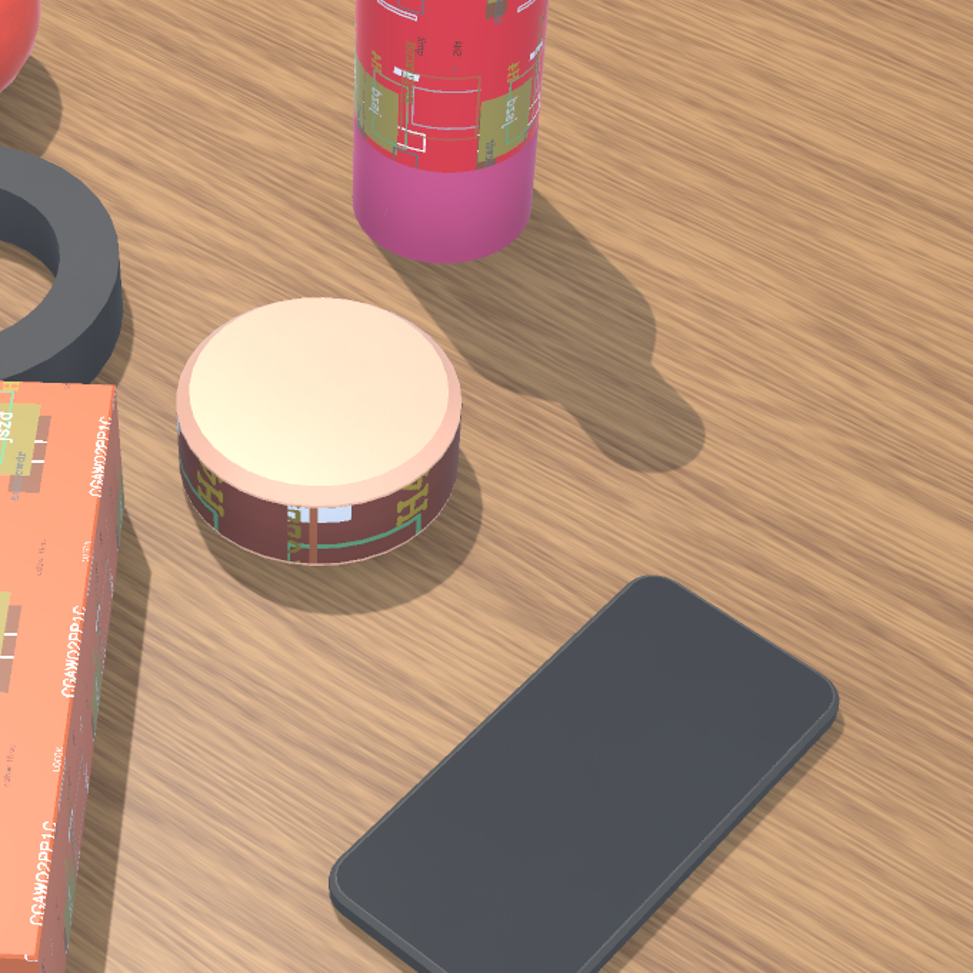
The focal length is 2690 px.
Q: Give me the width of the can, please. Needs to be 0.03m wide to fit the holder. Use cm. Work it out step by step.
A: Distance ≈ 78.9 cm
Edge pixels: (177, 431), (459, 431)
Size in the image = 459 - 177 = 282 px
True size = distance * size in the image / focal length = 78.9 * 282 / 2690 = 8.3 cm
